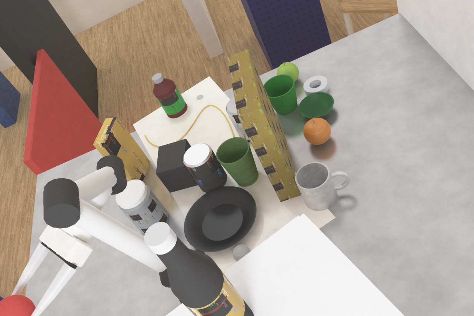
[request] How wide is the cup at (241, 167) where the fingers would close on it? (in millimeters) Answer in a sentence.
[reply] It's about 72 mm across.
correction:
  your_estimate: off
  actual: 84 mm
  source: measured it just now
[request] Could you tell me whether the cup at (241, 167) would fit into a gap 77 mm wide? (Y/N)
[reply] N
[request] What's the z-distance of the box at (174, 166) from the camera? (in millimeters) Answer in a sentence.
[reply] That's 1458 mm.
